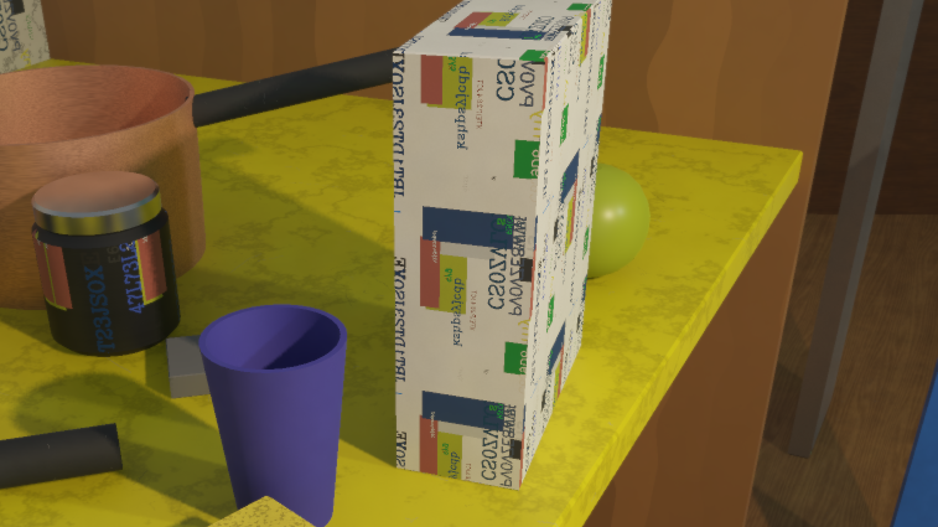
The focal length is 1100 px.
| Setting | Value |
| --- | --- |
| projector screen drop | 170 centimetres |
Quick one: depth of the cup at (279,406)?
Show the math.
Real size ≈ 9.1 cm
Edge pixels: (260, 498), (275, 305)
Apparent size = √((275 - 260)² + (498 - 305)²) = 194 px
Depth = focal length × real size / apparent size = 1100 × 9.1 / 194 = 51.6 cm
